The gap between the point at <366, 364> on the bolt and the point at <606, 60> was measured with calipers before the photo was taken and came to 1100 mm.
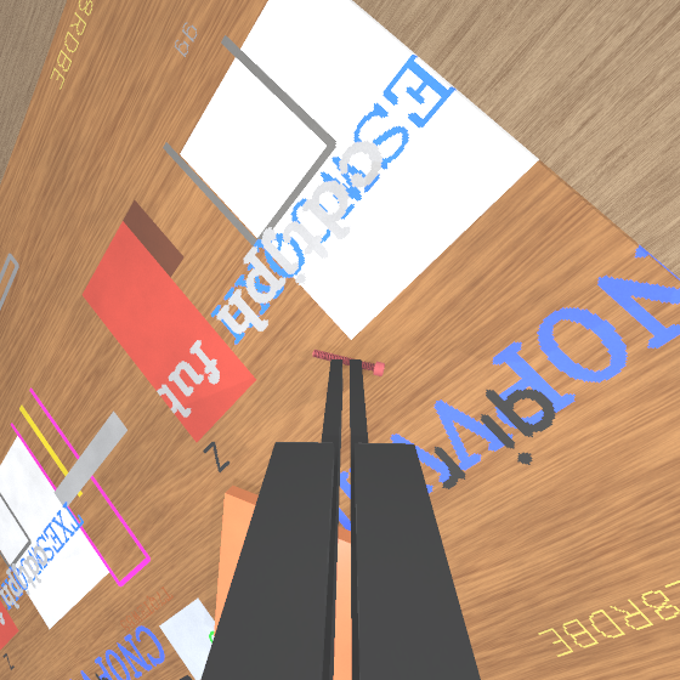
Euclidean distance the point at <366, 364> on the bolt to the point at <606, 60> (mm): 1100
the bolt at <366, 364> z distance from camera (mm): 113
